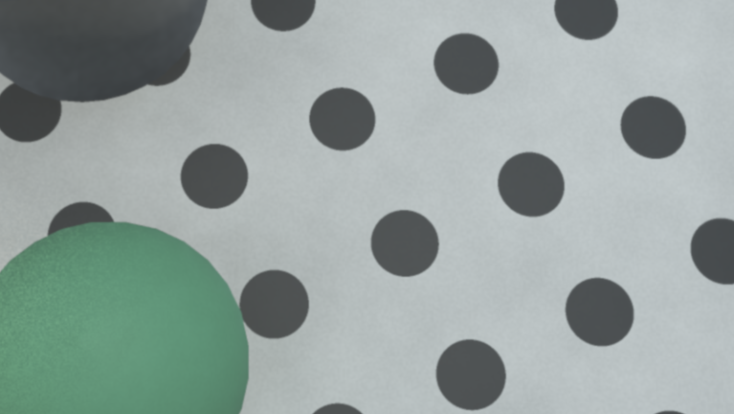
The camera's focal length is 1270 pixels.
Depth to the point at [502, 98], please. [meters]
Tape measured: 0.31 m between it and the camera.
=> 0.31 m
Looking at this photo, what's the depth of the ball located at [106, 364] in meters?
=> About 0.232 m
